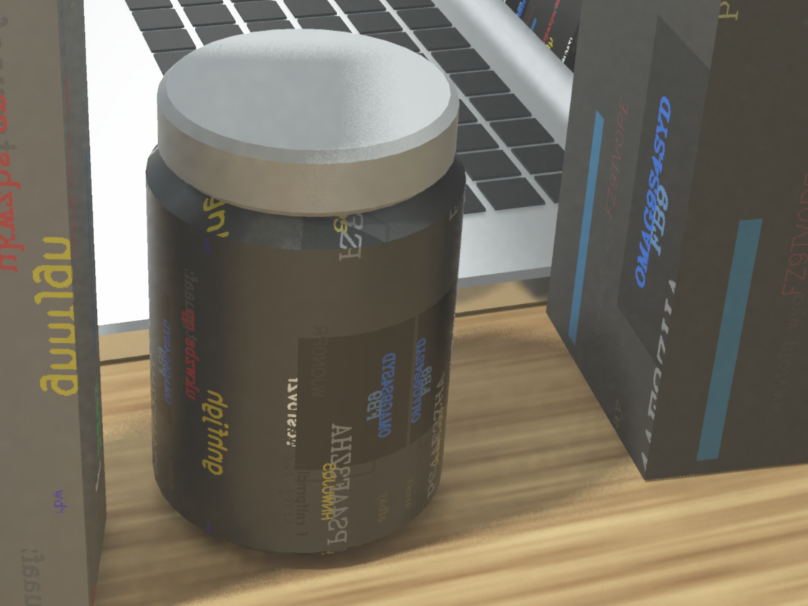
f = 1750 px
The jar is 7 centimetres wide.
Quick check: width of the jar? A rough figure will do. 7 centimetres
